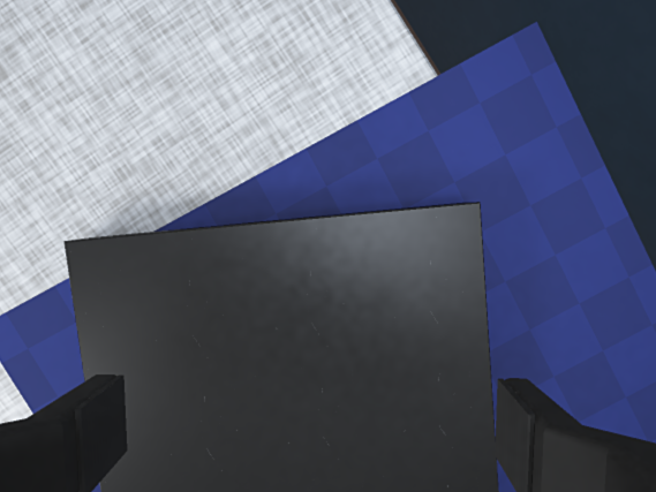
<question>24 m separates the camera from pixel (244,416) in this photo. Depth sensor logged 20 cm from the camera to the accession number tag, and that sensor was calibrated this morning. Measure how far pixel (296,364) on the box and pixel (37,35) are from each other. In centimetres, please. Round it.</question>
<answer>Roughly 24 cm</answer>
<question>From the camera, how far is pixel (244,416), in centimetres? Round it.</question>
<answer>About 24 cm, going by the photo. Is 24 m a typo?</answer>
